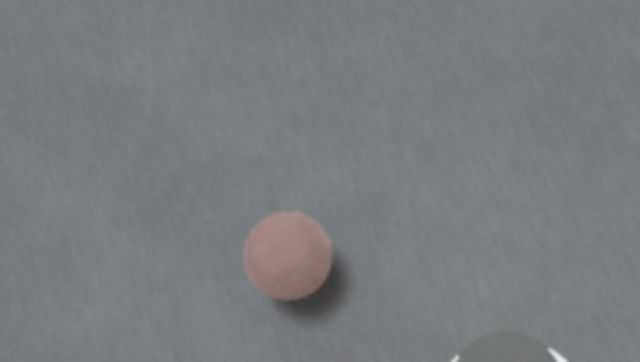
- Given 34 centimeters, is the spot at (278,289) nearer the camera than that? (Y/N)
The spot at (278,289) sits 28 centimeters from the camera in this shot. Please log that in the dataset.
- Y
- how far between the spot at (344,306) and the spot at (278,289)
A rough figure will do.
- 3 centimeters
